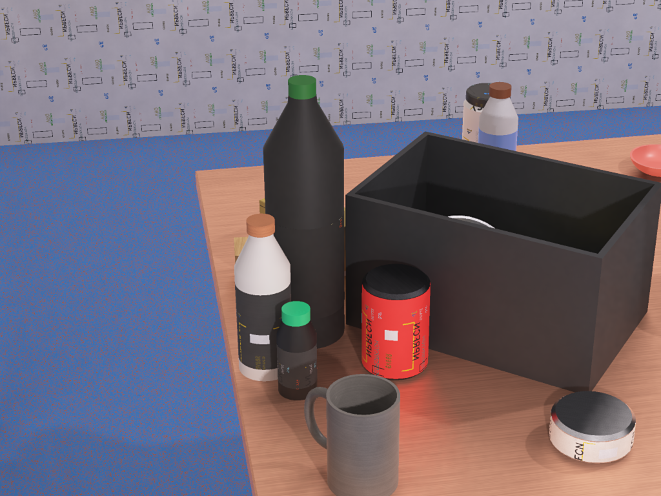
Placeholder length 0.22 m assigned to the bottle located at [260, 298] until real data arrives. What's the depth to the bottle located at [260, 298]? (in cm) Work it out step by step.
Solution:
Actual size ≈ 19.0 cm
Edges: (260, 213), (265, 380)
Size in the image = sqrt((265 - 260)^2 + (380 - 213)^2) = 167 px
Focal length ≈ 1340 px
Distance = focal length * actual size / size in the image = 1340 * 19.0 / 167 = 152.5 cm
